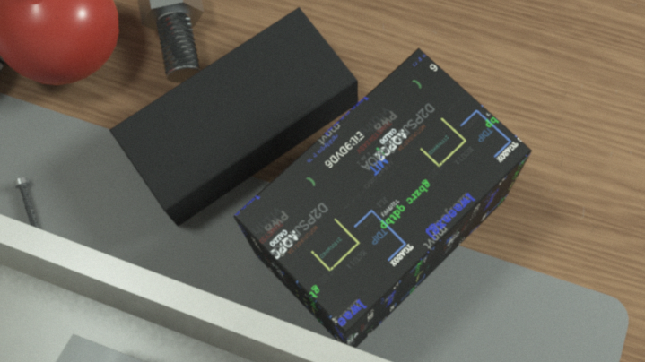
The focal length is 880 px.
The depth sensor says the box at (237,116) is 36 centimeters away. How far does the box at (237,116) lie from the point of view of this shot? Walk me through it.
Depth = 36.0 cm (from the question)
There's nothing to calculate: the depth is 36.0 cm.
